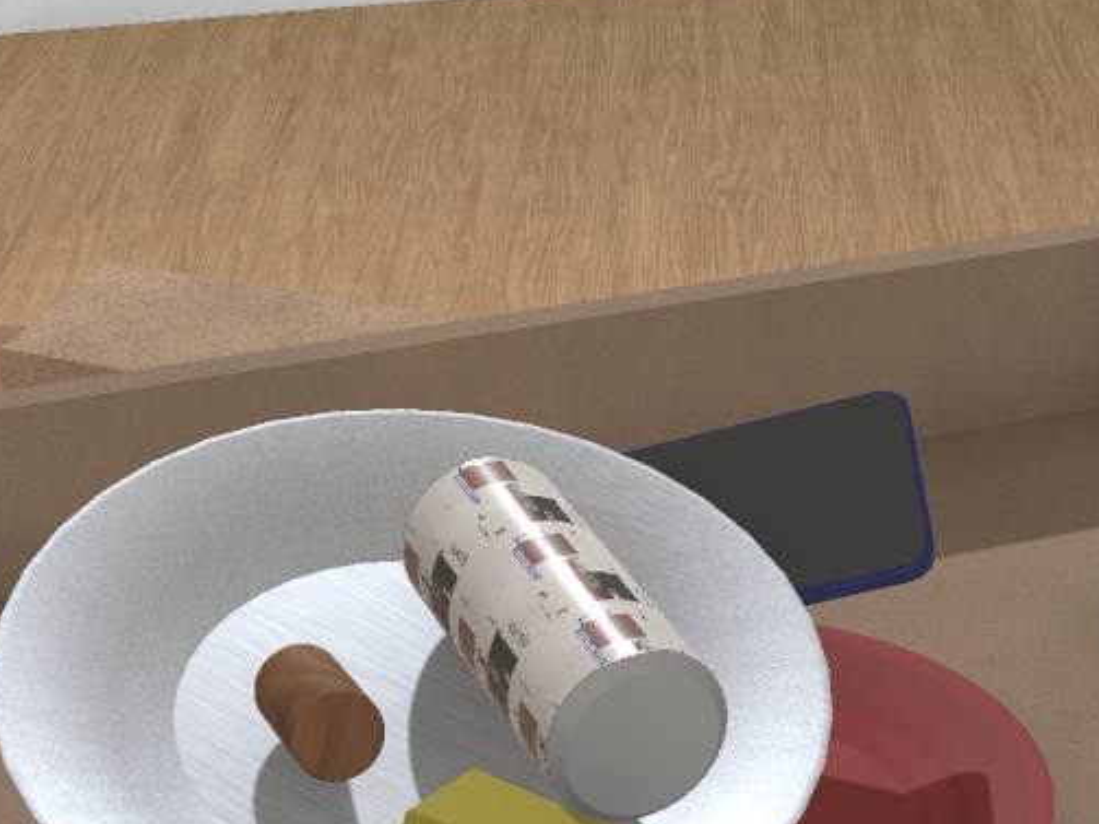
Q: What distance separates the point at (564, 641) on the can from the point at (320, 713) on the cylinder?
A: 7.5 cm
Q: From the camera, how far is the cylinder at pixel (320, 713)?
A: 74.8 cm
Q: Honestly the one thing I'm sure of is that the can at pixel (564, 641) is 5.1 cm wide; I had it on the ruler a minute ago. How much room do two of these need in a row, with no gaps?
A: 10.2 cm
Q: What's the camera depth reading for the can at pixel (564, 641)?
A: 72 cm
